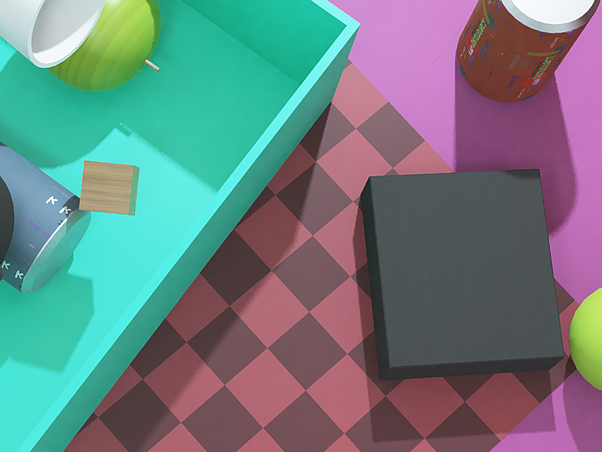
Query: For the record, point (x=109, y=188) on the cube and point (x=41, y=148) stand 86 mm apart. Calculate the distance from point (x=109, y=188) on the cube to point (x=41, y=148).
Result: 86 mm
